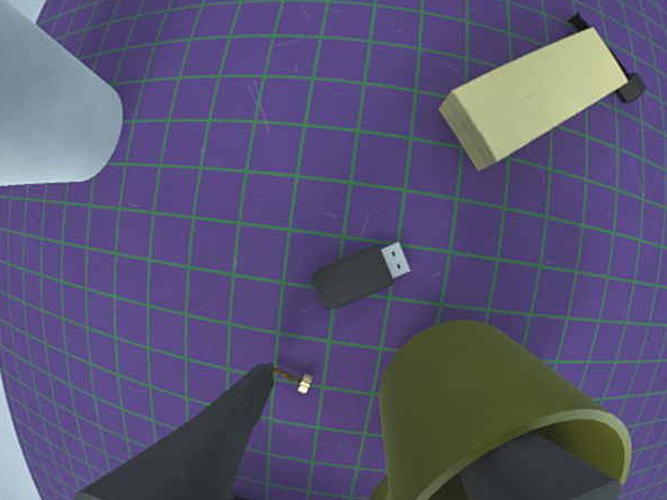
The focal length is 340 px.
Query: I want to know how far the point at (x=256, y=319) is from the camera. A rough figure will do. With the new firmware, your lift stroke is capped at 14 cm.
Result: 16 cm
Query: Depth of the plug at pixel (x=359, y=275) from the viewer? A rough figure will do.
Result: 15 cm
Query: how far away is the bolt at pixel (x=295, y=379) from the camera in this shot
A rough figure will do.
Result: 16 cm
